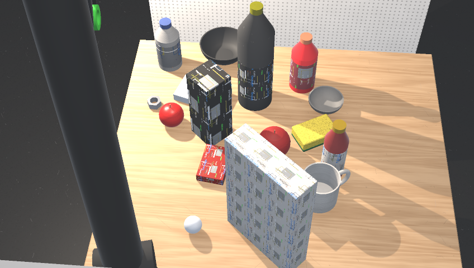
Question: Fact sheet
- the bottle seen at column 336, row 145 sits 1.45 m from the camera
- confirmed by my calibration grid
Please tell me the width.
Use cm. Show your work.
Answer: Distance ≈ 145.0 cm (from the question)
Endpoints: (323, 142), (347, 147)
Span in the image = √((347 − 323)² + (147 − 142)²) = 25 px
Focal length ≈ 660 px
Real span = distance × span in the image ÷ focal length = 145.0 × 25 ÷ 660 = 5.5 cm
